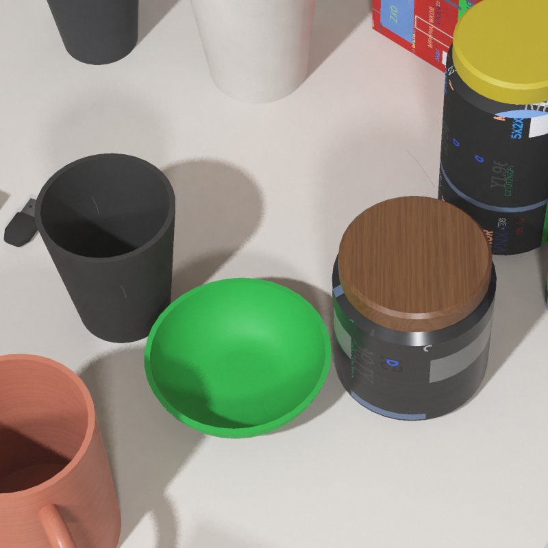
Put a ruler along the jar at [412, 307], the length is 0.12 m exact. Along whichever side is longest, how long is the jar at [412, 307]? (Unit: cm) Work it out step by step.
Physical size ≈ 12.0 cm (from the question)
So the length is 12.0 cm.
